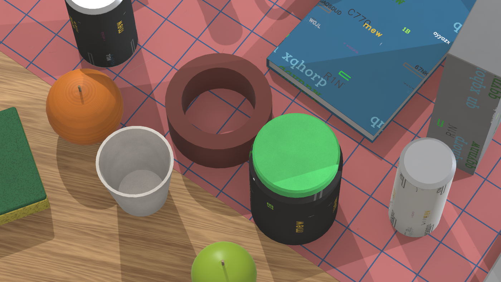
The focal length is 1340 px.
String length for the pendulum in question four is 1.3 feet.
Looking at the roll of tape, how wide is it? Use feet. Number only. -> 0.4
